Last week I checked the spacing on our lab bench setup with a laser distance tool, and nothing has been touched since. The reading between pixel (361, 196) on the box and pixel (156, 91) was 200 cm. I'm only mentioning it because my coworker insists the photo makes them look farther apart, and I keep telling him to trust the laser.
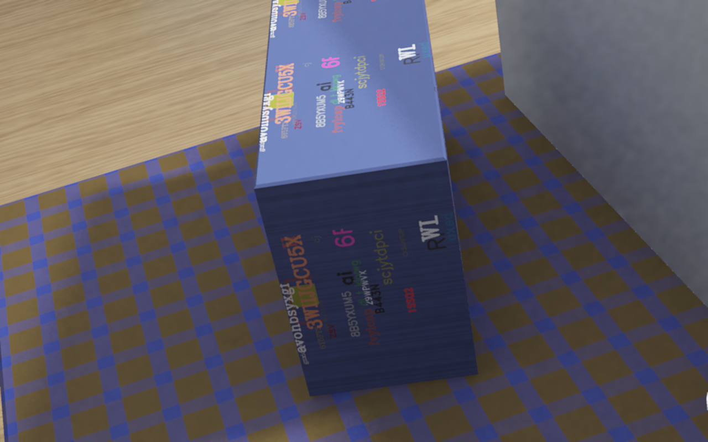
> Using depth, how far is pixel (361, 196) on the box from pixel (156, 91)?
200 cm
